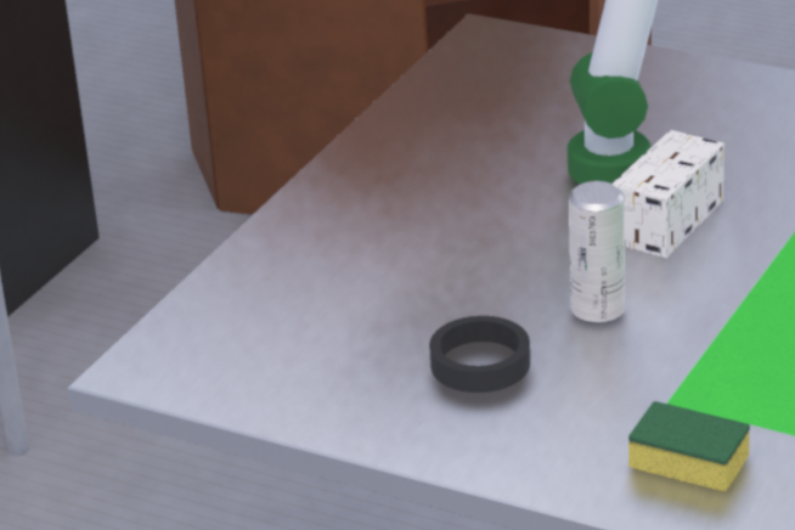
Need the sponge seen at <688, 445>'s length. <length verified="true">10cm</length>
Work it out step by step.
Real size = 10.0 cm (your figure)
No estimate is needed, so the answer is 10.0 cm.
